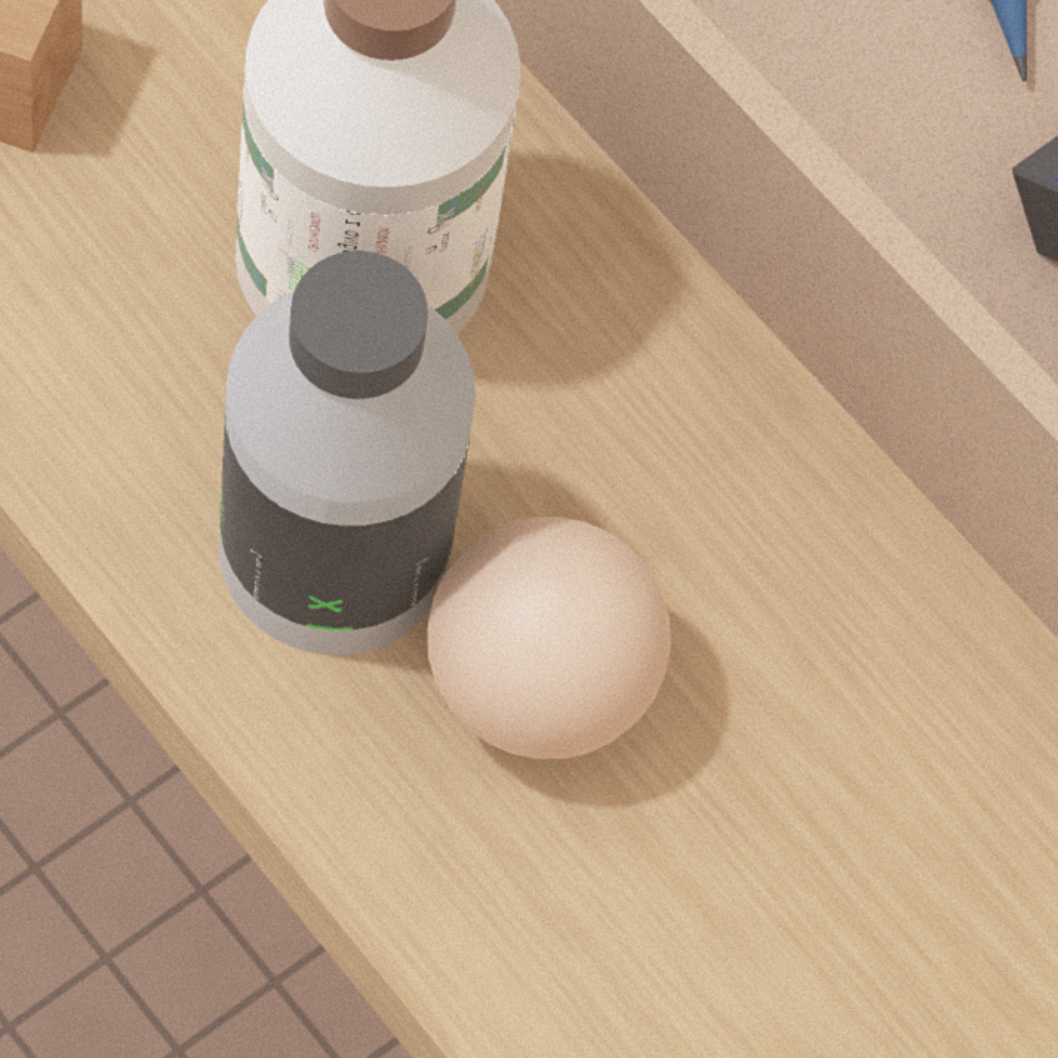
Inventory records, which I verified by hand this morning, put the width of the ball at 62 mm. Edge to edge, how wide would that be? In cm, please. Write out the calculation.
Physical size ≈ 6.2 cm (your figure)
Answer: 6.2 cm
